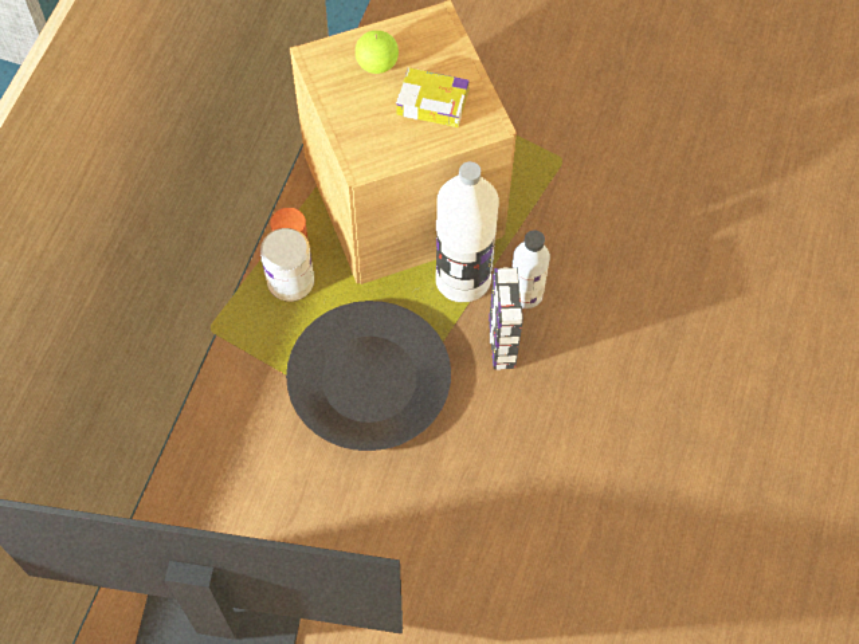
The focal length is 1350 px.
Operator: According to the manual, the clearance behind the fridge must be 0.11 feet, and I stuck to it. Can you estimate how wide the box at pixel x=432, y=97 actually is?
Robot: 0.3 feet
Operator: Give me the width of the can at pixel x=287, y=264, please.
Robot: 0.2 feet
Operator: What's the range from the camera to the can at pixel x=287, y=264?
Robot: 6.7 feet
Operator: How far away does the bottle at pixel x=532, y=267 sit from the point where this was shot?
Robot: 6.6 feet
